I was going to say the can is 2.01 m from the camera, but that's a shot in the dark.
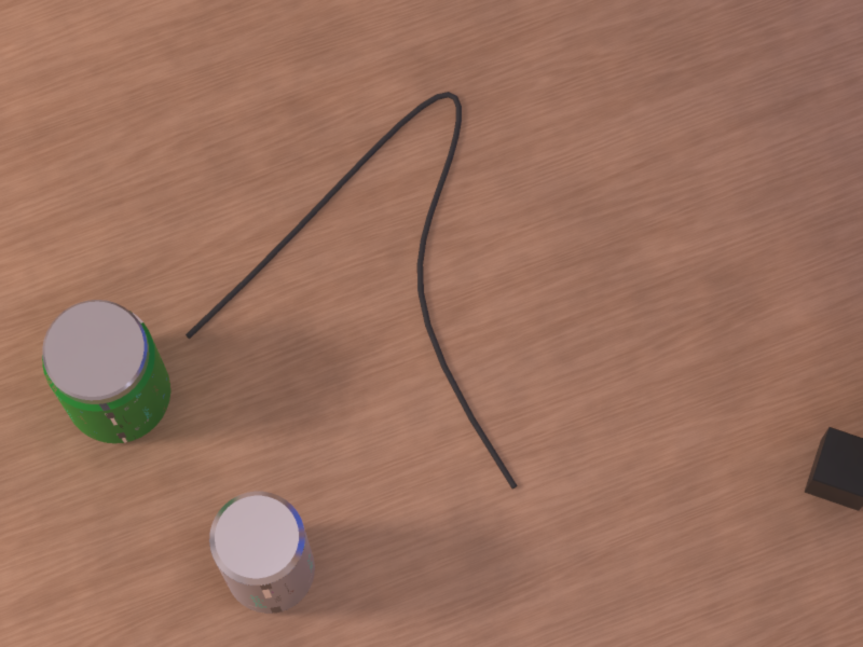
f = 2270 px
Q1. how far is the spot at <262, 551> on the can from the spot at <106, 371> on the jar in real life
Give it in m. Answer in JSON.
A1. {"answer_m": 0.17}

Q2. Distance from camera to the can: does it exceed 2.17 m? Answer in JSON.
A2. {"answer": false}

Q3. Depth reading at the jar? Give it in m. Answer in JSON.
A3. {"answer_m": 1.6}

